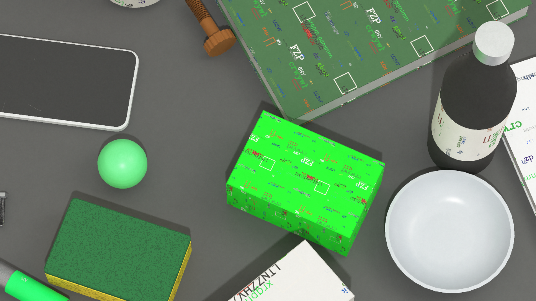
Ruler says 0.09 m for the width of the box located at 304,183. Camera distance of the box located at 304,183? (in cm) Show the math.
True span = 9.0 cm (as stated)
Edge pixels: (241, 154), (367, 211)
Apparent span = √((367 - 241)² + (211 - 154)²) = 138 px
Focal length ≈ 1830 px
Distance from the camera = focal length · true span / apparent span = 1830 · 9.0 / 138 = 119.3 cm
